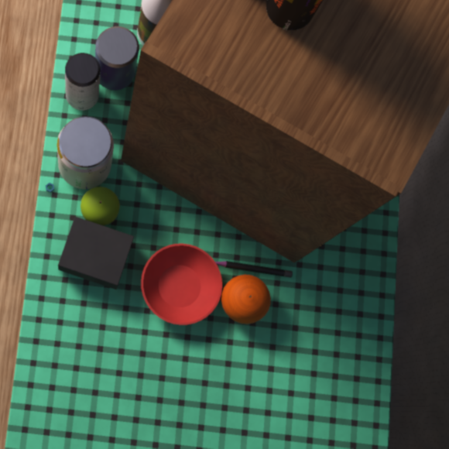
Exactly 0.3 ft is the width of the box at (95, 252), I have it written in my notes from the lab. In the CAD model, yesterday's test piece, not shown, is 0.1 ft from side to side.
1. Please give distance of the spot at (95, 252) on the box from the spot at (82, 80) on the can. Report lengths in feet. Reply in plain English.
I get 0.8 ft.
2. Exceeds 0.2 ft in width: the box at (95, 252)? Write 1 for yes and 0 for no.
1
